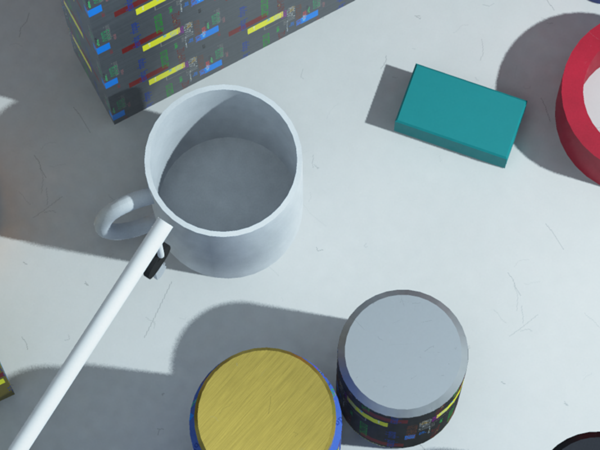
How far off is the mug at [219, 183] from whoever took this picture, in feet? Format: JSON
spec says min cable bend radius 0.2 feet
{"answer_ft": 5.8}
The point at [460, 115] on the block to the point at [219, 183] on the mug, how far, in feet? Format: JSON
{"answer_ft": 0.5}
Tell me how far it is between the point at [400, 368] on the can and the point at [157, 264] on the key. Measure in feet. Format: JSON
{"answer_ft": 0.6}
